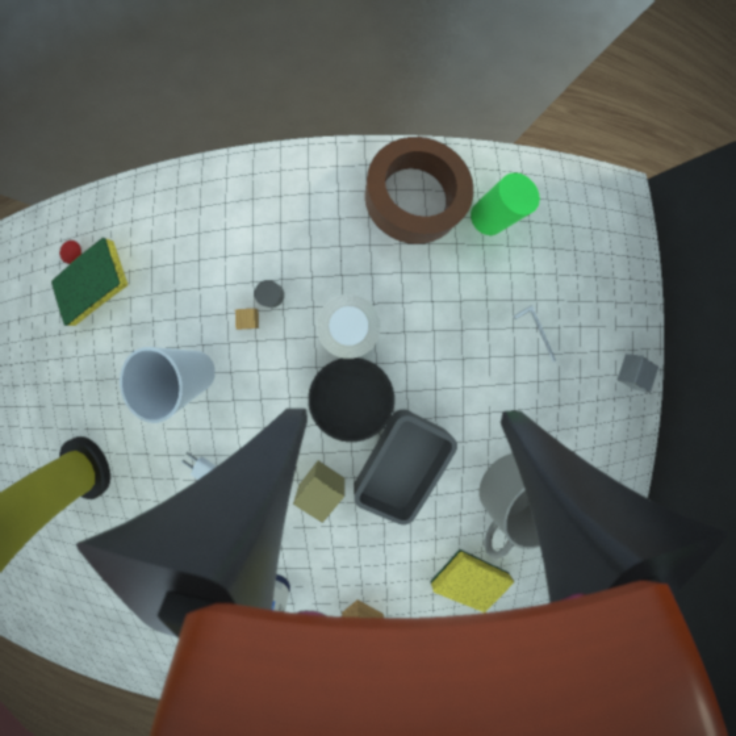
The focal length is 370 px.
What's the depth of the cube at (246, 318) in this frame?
371 millimetres.
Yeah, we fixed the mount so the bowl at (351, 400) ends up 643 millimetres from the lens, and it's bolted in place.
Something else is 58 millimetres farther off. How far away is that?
701 millimetres.
